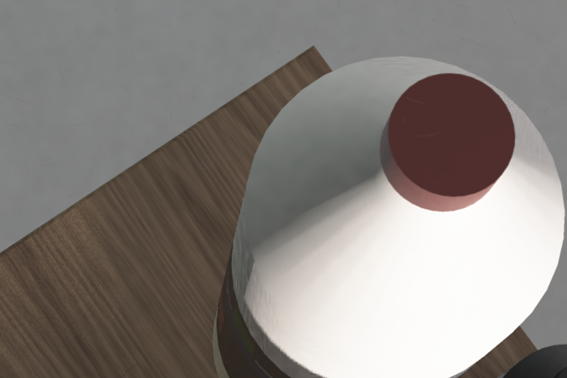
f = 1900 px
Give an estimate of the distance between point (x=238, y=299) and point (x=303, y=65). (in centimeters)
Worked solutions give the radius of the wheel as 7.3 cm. 20.6 cm
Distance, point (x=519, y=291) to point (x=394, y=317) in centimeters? 3.6 cm
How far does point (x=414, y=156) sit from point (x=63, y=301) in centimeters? 32.5 cm
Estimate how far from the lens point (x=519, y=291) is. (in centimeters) 50.5 cm
